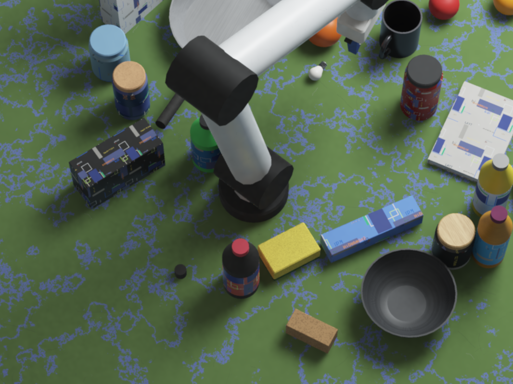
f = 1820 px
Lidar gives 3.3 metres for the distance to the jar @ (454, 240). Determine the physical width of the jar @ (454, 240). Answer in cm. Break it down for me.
Depth ≈ 330.0 cm (as stated)
Endpoints: (434, 236), (473, 246)
Size in the image = √((473 − 434)² + (246 − 236)²) = 40 px
Real size = depth × size in the image ÷ focal length = 330.0 × 40 ÷ 1820 = 7.3 cm
